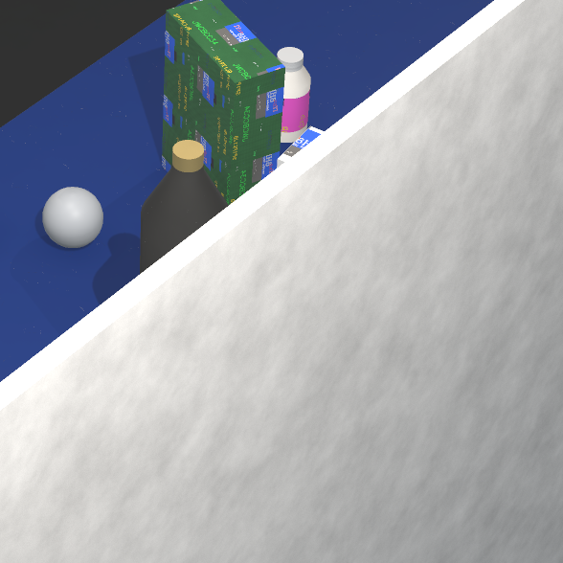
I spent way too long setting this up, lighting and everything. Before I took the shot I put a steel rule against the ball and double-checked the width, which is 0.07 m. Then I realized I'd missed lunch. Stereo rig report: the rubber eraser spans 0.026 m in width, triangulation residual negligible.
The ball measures 0.07 m across.
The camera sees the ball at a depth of 2.93 m.
